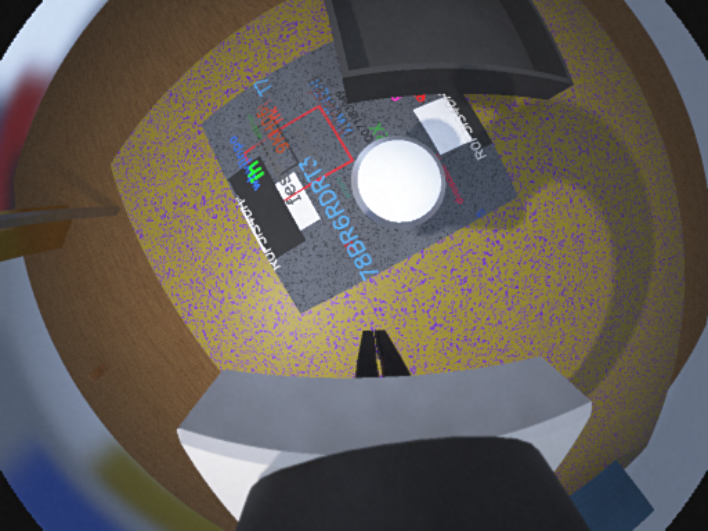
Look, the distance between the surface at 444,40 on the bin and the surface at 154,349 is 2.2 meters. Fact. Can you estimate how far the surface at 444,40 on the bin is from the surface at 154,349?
I'll go with the given 2.2 meters.
